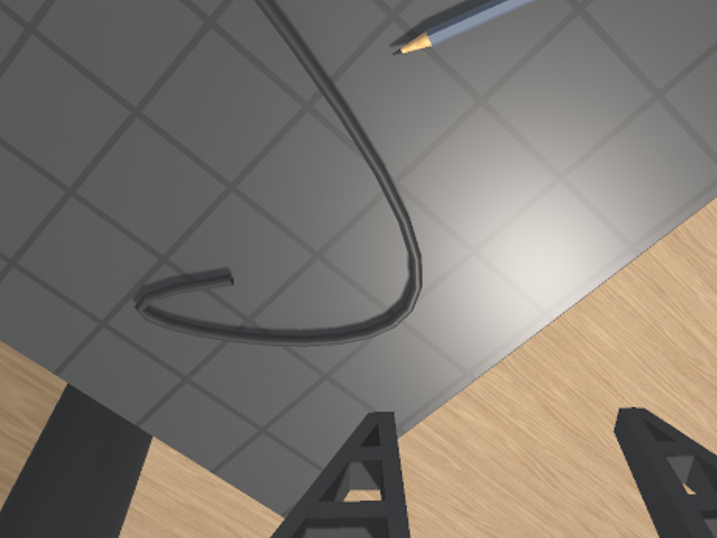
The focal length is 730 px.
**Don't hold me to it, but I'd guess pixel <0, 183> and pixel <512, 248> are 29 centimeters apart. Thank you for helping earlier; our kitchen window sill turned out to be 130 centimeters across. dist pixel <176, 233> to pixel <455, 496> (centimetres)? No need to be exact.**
~149 centimeters.

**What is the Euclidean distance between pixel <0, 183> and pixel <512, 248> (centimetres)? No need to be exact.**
~25 centimeters.

